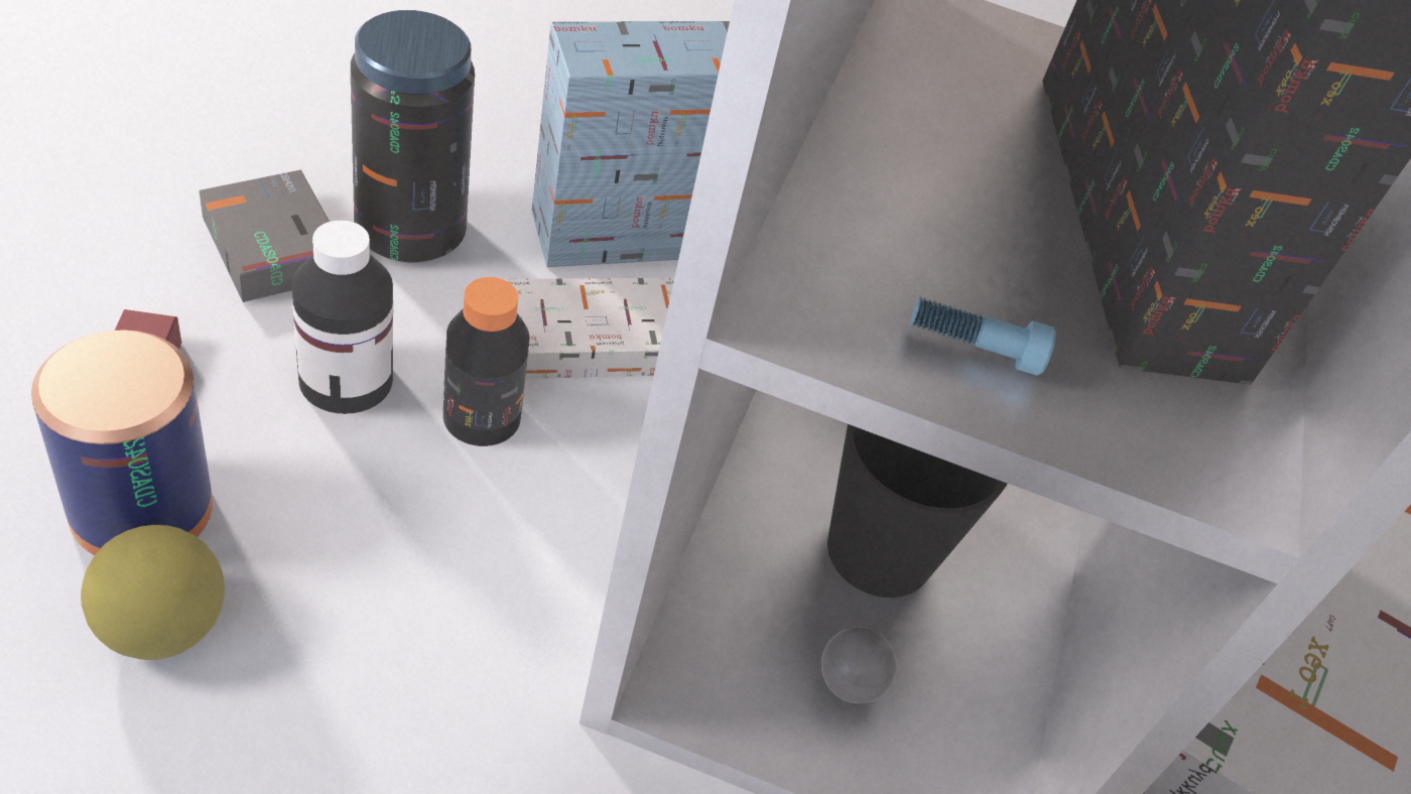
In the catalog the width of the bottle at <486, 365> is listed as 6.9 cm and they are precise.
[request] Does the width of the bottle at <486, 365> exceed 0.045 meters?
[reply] Yes
